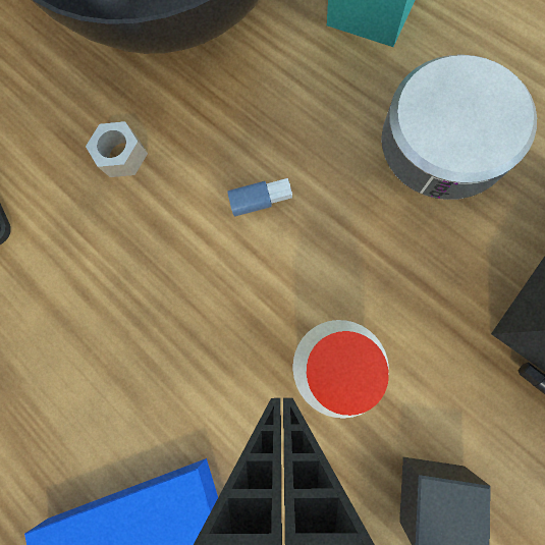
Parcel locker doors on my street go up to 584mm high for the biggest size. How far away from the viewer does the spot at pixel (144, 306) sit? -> 256mm.
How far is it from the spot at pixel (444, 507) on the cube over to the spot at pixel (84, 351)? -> 227mm.
